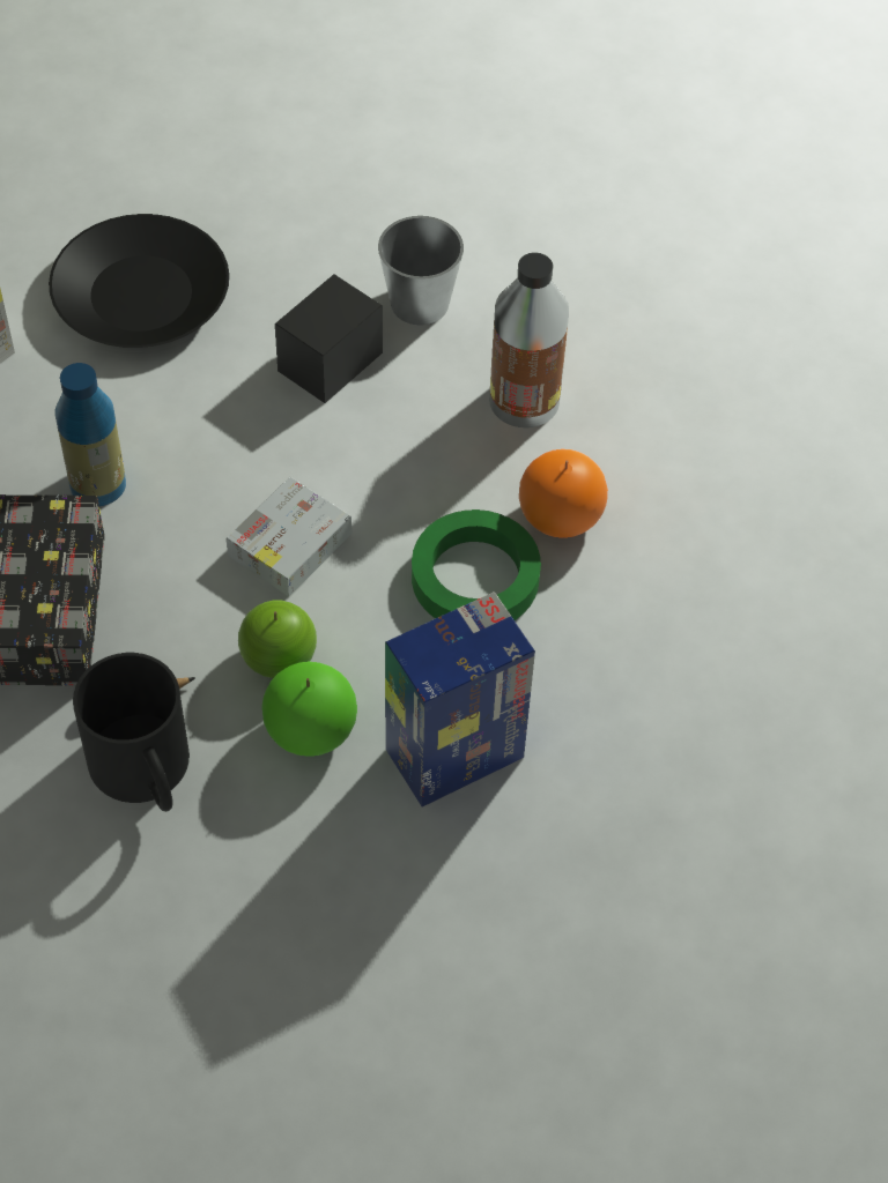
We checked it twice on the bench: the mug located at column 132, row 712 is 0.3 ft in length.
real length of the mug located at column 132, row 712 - 0.3 ft.
